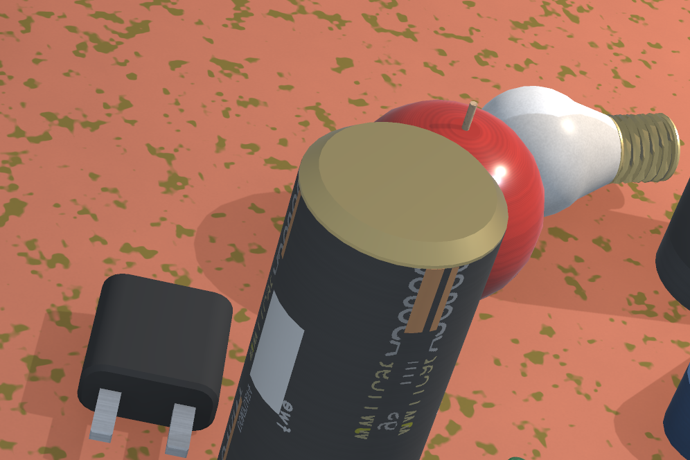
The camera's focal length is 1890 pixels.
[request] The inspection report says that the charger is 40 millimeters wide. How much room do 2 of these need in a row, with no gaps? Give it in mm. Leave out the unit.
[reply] 80
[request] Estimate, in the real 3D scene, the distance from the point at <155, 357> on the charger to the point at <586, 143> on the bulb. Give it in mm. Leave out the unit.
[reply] 184
